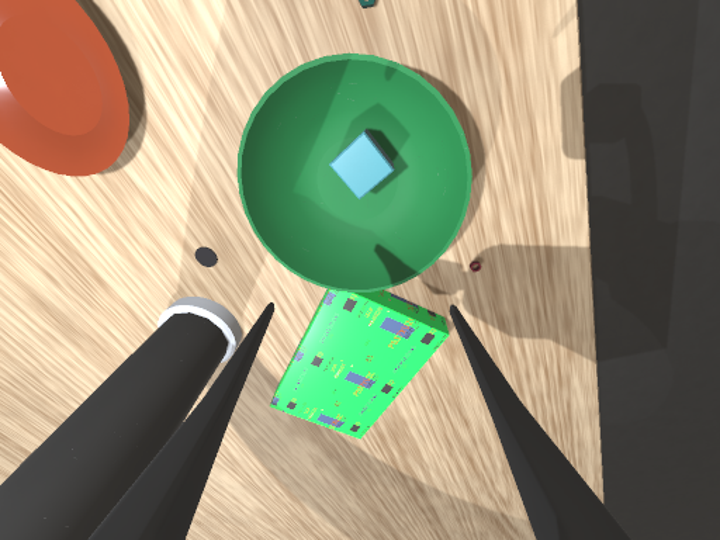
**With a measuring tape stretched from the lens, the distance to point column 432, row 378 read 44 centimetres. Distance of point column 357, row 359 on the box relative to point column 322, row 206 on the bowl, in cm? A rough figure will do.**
20 centimetres

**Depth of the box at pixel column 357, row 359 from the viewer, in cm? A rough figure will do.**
38 centimetres

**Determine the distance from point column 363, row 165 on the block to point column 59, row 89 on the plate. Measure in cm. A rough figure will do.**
30 centimetres

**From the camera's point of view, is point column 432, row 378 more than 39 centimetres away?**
yes

